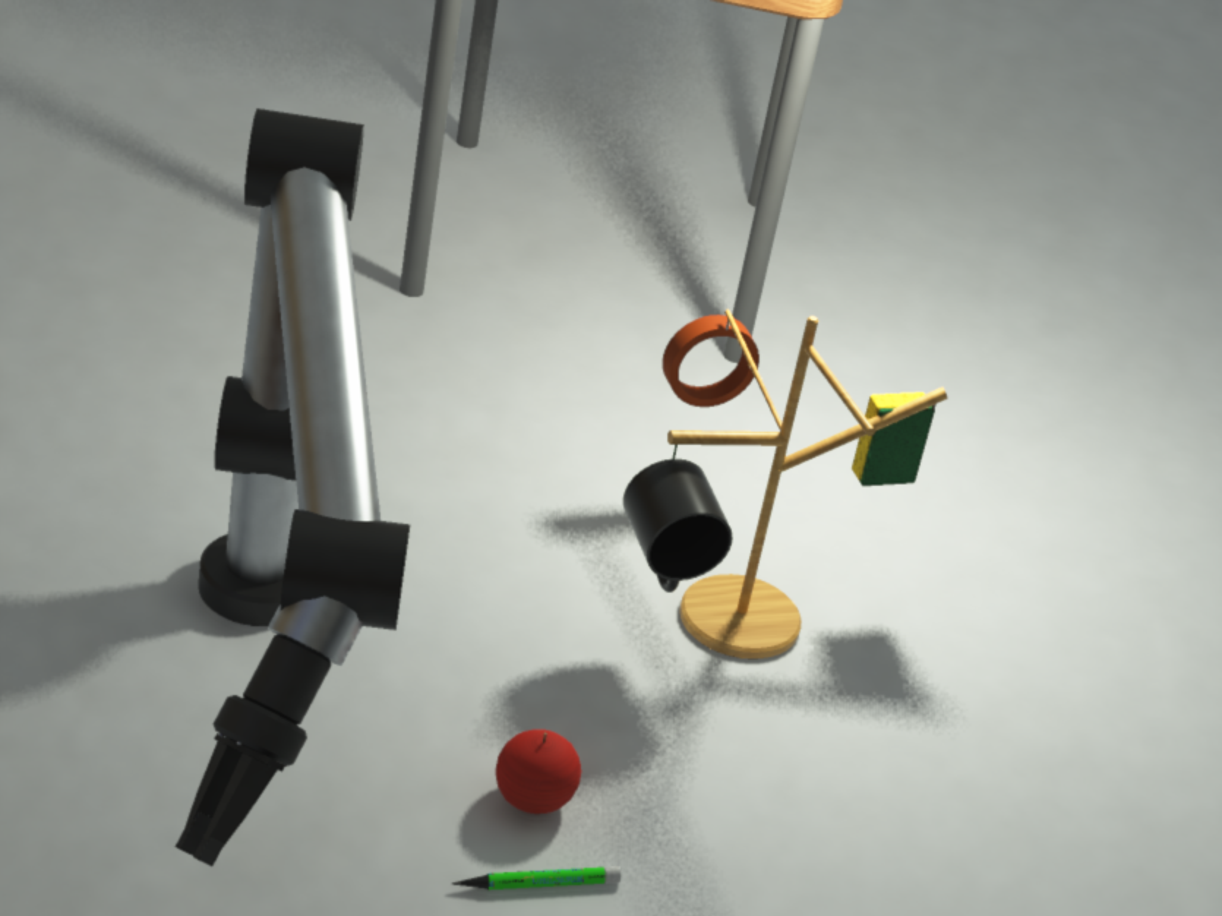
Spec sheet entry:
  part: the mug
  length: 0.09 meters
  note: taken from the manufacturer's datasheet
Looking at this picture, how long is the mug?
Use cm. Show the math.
Real span = 9.0 cm (given)
No estimate is needed, so the answer is 9.0 cm.
